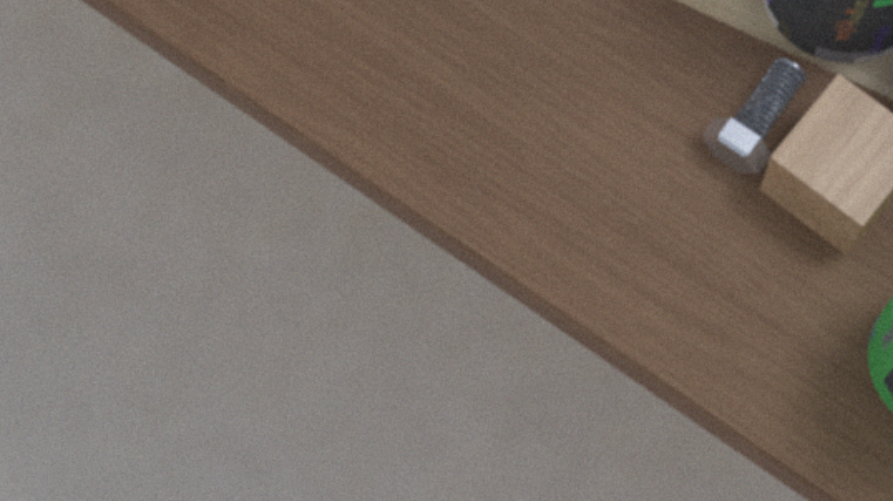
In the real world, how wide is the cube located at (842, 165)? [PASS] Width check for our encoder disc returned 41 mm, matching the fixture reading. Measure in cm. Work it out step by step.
Depth ≈ 78.4 cm
Edge pixels: (795, 127), (890, 199)
Size in the image = sqrt((890 - 795)^2 + (199 - 127)^2) = 119 px
Focal length ≈ 1980 px
Physical size = depth * size in the image / focal length = 78.4 * 119 / 1980 = 4.7 cm
